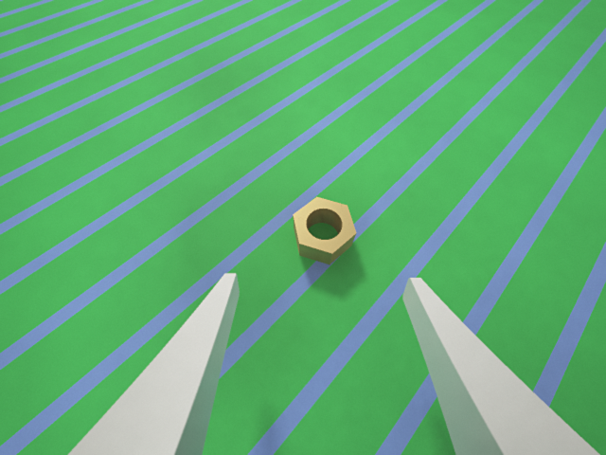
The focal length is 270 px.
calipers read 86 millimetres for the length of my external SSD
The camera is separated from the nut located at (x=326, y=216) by 166 millimetres.
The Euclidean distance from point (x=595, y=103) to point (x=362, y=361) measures 291 millimetres.
